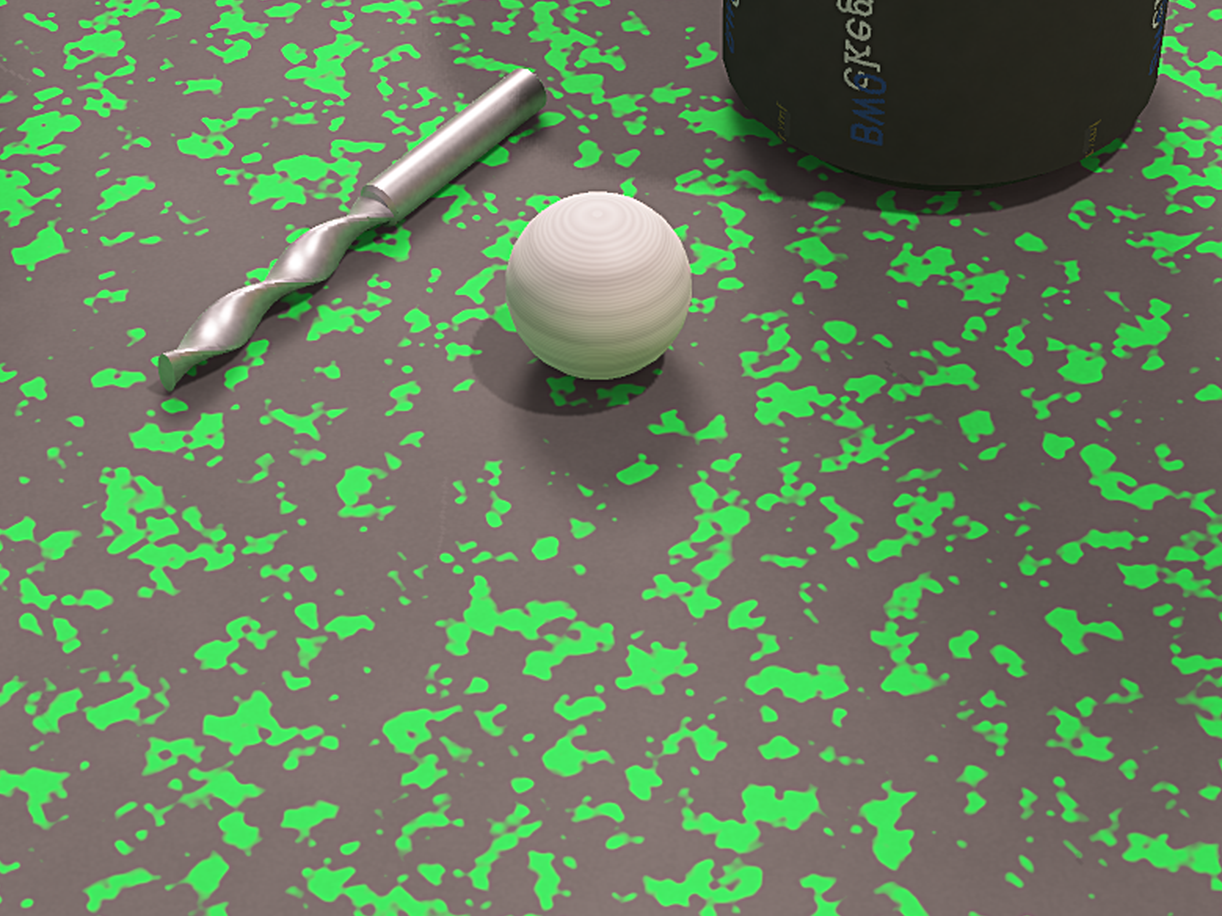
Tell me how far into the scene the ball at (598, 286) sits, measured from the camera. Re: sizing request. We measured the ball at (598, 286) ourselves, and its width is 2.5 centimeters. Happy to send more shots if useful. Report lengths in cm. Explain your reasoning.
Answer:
True span = 2.5 cm (as stated)
Opposite edges: (505, 285), (691, 285)
Span in the image = 691 − 505 = 186 px
Focal length ≈ 3110 px
Distance from the camera = focal length × true span / span in the image = 3110 × 2.5 / 186 = 41.8 cm
